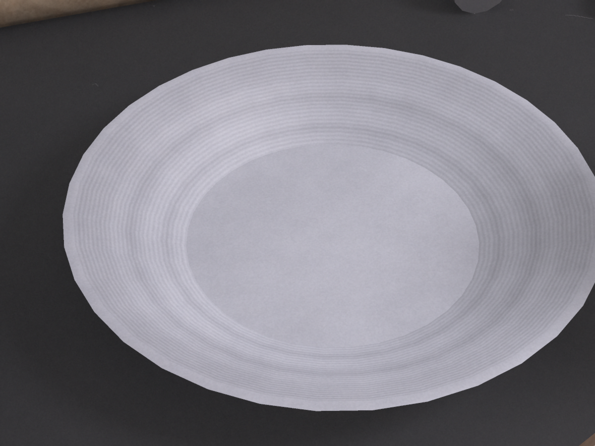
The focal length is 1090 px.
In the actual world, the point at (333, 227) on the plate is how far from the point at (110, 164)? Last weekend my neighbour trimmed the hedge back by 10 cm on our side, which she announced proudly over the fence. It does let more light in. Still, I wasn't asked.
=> 7.5 cm
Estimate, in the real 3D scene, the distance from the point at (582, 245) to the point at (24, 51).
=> 23.6 cm
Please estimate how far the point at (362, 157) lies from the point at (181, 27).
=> 11.3 cm
